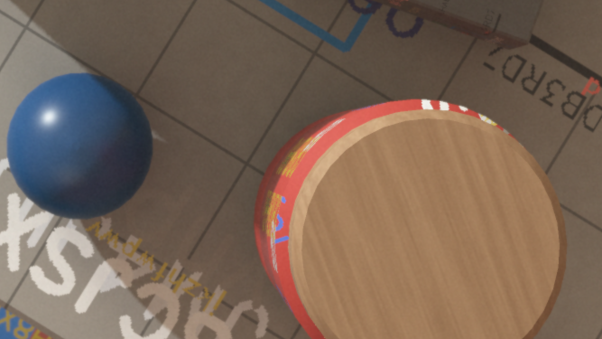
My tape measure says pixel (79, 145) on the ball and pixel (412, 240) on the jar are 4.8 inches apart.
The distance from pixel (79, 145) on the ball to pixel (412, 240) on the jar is 4.8 inches.
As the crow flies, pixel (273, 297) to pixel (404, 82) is 2.8 inches.
